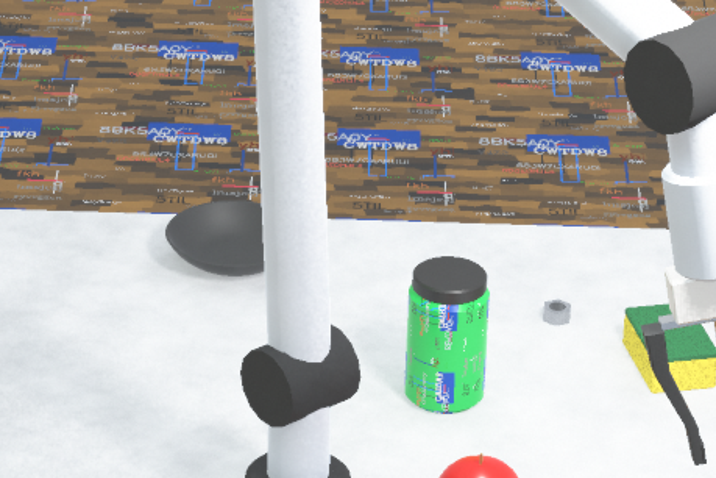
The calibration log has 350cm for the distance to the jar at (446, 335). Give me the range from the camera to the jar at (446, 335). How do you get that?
Distance from the camera = 350.0 cm (from the question)
Answer: 350.0 cm
